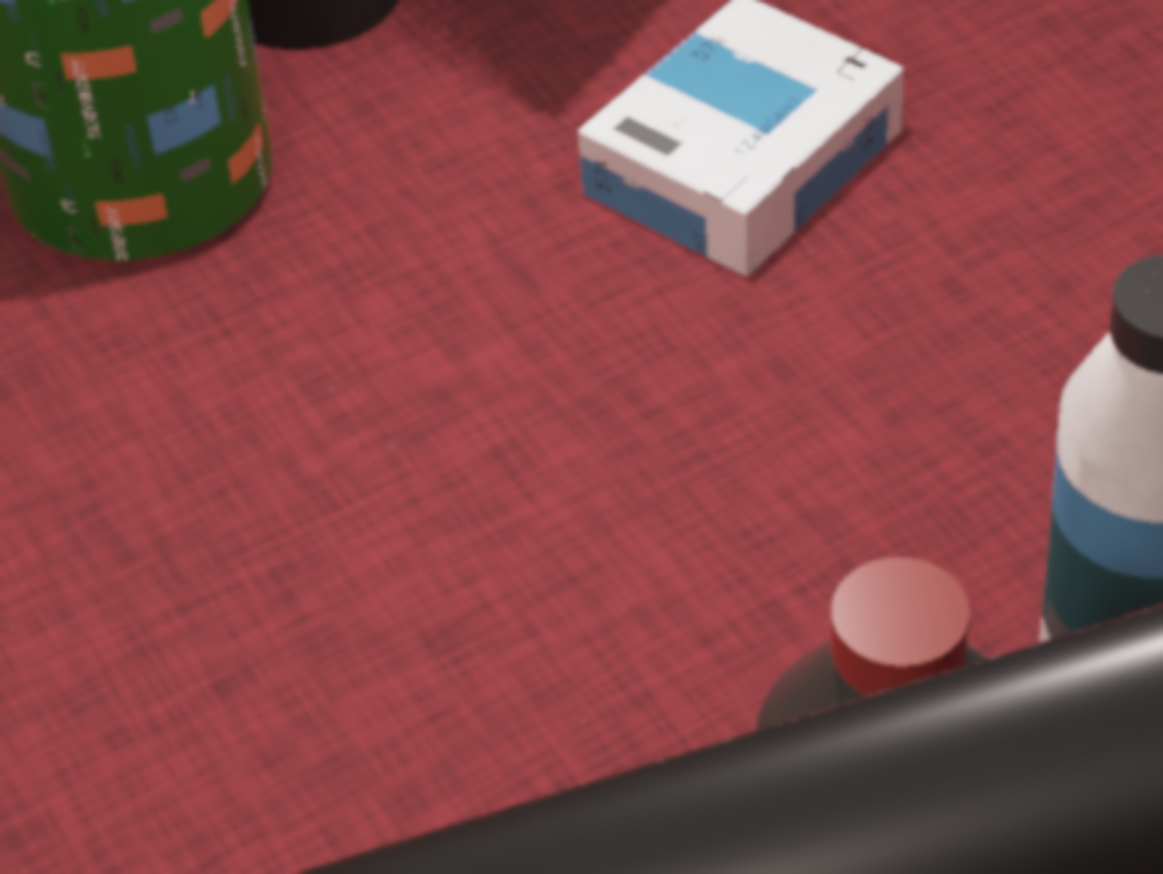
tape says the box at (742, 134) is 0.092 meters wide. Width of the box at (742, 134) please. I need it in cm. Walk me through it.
Physical size = 9.2 cm (as stated)
Answer: 9.2 cm
